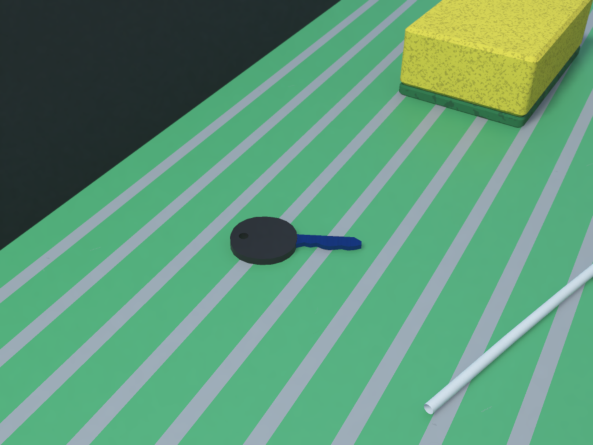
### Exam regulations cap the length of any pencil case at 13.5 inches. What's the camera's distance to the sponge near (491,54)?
13.9 inches

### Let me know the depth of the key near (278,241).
11.4 inches

